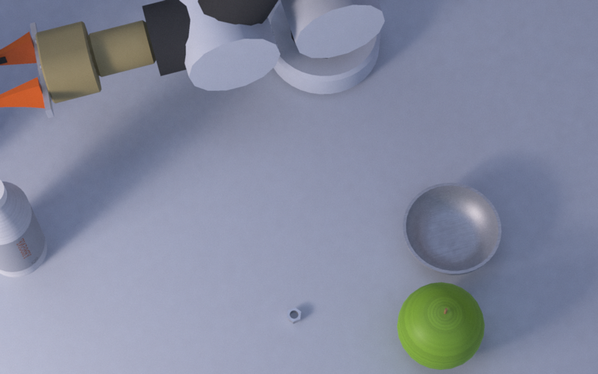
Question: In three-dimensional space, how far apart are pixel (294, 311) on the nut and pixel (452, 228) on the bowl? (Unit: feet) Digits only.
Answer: 0.6

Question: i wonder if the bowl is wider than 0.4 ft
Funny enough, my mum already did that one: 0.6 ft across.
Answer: yes

